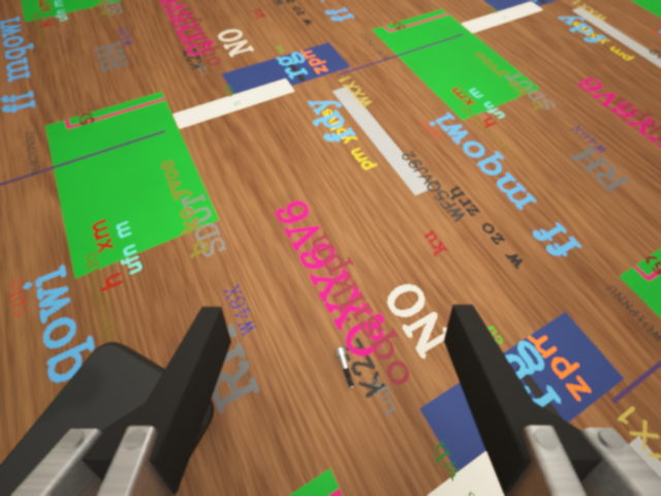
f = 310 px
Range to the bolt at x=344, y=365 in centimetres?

16.2 centimeters from the camera.

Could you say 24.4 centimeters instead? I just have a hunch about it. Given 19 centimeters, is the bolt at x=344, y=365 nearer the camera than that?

Yes.

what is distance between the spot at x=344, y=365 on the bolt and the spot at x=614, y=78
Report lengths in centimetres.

Just about 35.8 centimeters.

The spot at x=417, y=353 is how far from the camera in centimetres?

Around 17 centimeters.

